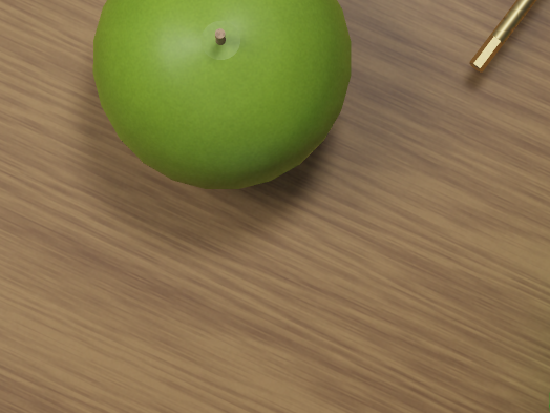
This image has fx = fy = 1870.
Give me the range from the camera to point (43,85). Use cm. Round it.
54 cm

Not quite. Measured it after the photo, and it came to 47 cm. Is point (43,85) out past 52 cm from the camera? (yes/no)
no

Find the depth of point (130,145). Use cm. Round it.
44 cm

